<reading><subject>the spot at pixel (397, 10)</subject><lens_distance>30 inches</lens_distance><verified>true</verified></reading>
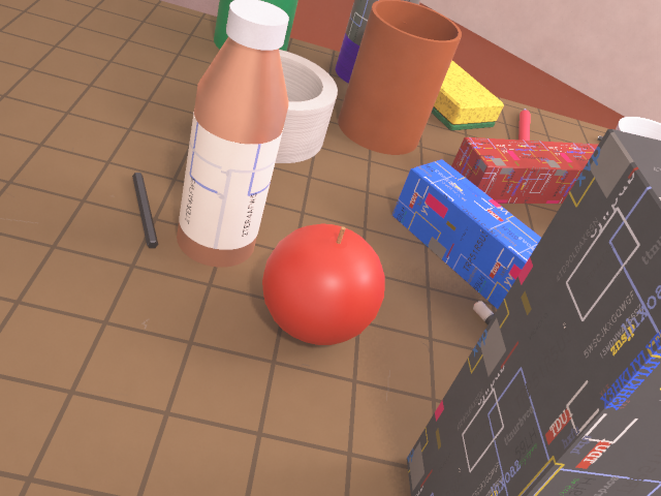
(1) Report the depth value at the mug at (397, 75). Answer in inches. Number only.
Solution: 28
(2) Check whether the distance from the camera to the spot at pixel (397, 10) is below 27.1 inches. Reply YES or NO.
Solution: NO
